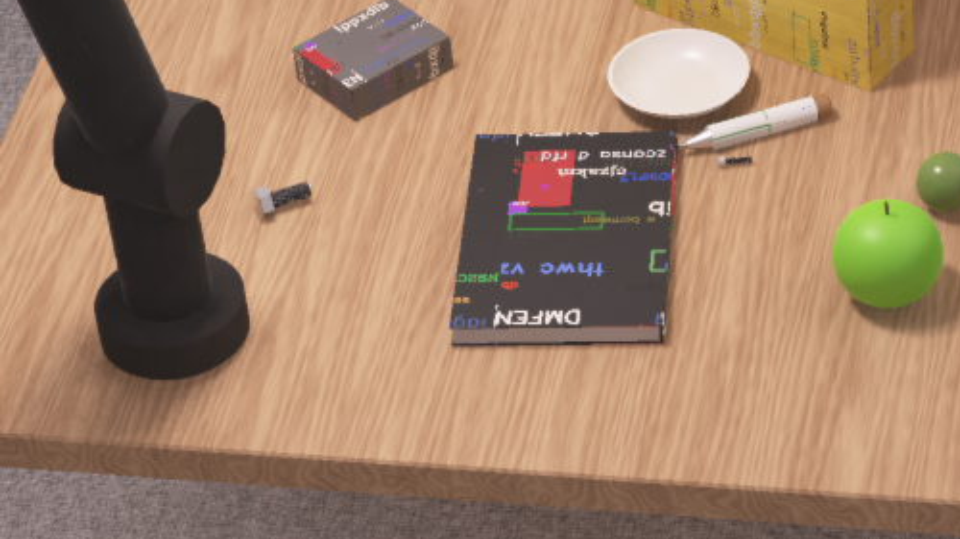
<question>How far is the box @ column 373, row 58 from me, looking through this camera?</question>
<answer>2.65 m.</answer>
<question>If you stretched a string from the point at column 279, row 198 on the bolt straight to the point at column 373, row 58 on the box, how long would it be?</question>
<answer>0.14 m.</answer>
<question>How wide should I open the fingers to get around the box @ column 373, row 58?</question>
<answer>0.09 m.</answer>
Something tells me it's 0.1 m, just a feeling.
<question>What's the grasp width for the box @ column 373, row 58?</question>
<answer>0.09 m.</answer>
